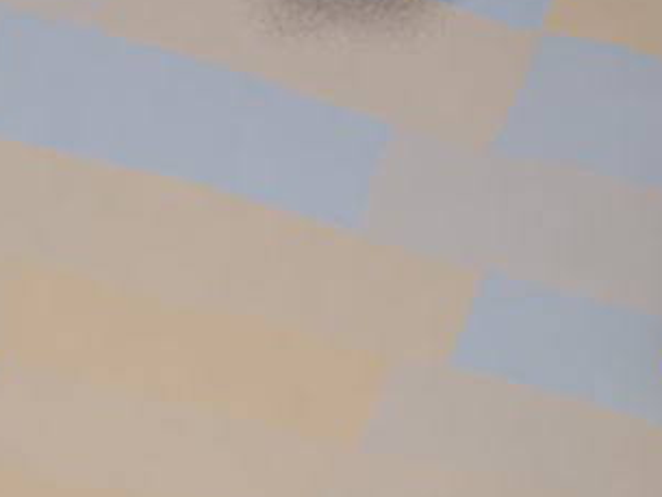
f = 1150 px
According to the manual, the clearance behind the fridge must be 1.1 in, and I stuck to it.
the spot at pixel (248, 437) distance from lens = 8 in
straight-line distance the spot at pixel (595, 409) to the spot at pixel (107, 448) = 3.4 in
